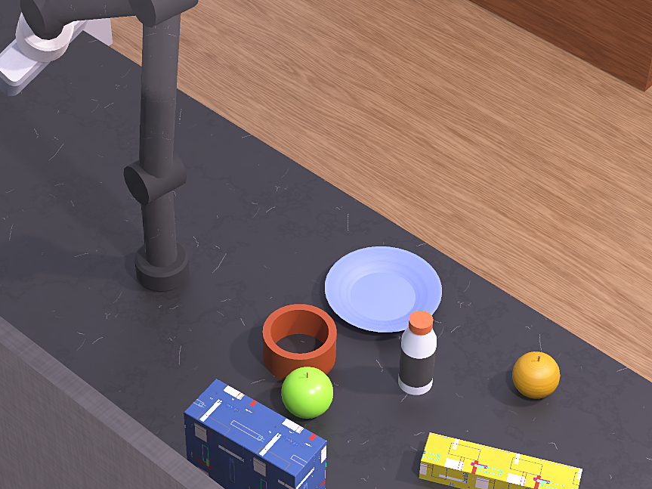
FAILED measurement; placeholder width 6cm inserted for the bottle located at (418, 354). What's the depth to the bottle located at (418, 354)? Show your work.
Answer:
Actual size ≈ 4.4 cm
Edge pixels: (400, 351), (435, 354)
Size in the image = sqrt((435 - 400)^2 + (354 - 351)^2) = 35 px
Focal length ≈ 1590 px
Distance = focal length * actual size / size in the image = 1590 * 4.4 / 35 = 199.9 cm
